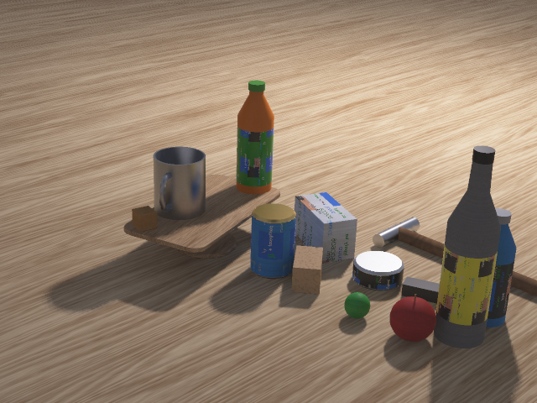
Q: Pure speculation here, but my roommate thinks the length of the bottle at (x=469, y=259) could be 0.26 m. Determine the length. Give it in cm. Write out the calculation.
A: Depth: about 129.6 cm
Endpoints: (456, 346), (485, 146)
Apparent size = sqrt((485 - 456)^2 + (346 - 146)^2) = 202 px
Focal length: about 900 px
Real size = depth * apparent size / focal length = 129.6 * 202 / 900 = 29.1 cm
